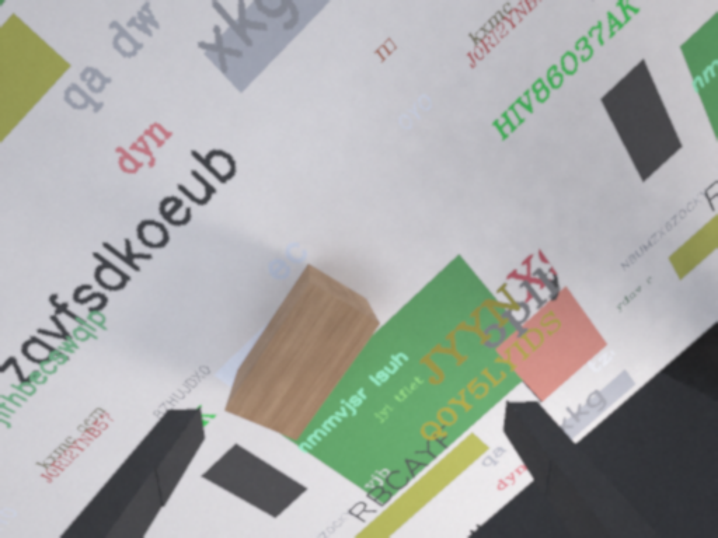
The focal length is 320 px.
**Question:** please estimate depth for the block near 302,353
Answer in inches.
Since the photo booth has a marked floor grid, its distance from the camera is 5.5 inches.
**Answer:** 5.5 inches.

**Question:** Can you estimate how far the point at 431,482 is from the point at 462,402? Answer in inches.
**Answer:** ~2.6 inches.

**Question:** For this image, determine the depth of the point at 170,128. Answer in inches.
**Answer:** ~5.3 inches.

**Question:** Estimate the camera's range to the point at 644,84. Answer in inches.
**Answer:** ~6.6 inches.

